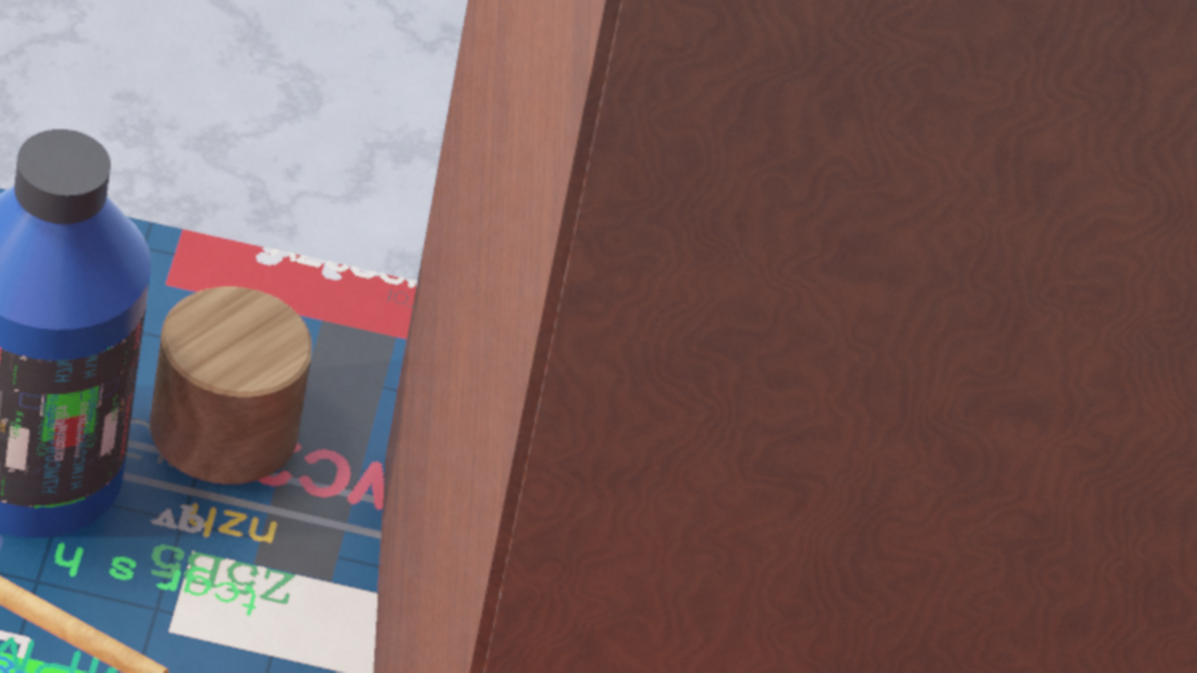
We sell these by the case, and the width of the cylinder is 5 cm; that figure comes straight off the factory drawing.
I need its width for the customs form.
The width across the cylinder works out to 5 cm.
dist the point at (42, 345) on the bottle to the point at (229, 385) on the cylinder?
Measured point to point, the point at (42, 345) on the bottle and the point at (229, 385) on the cylinder are 9 cm apart.
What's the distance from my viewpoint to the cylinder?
The scene depth at the cylinder is 190 cm.
